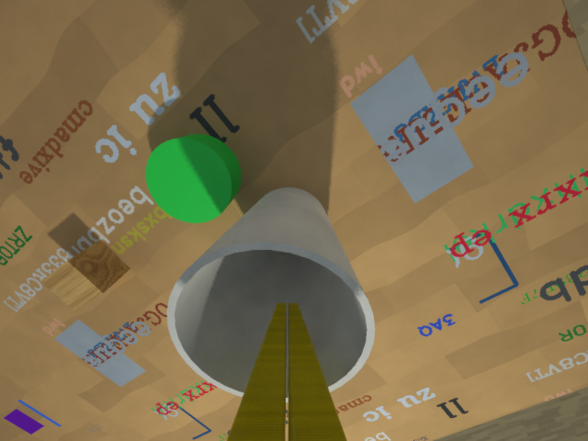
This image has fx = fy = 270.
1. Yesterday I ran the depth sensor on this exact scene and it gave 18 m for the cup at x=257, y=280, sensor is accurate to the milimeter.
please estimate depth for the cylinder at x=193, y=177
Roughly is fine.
17 centimeters
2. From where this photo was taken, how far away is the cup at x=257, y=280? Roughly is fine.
It looks closer to 18 centimeters, so I'd double-check that 18 m.
